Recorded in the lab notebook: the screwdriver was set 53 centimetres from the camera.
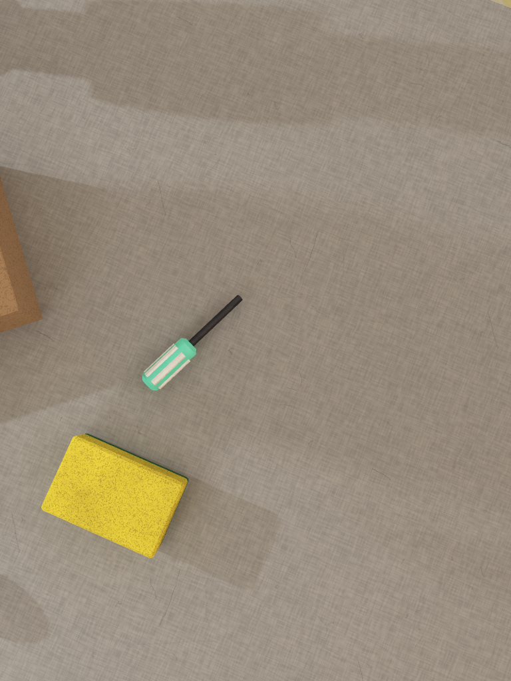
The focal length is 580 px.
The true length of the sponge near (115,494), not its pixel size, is 11 centimetres.
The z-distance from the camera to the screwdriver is 53 centimetres.
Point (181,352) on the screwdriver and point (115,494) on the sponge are 14 centimetres apart.
